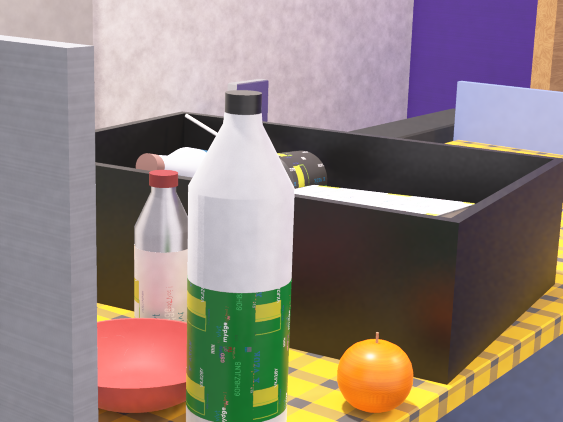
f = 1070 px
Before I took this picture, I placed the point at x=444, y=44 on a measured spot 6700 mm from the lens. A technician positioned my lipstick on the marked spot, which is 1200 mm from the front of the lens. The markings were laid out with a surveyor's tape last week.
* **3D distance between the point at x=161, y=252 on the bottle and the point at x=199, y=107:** 4345 mm
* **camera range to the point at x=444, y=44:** 6700 mm
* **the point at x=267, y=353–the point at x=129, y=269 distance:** 536 mm
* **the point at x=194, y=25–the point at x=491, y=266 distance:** 4286 mm
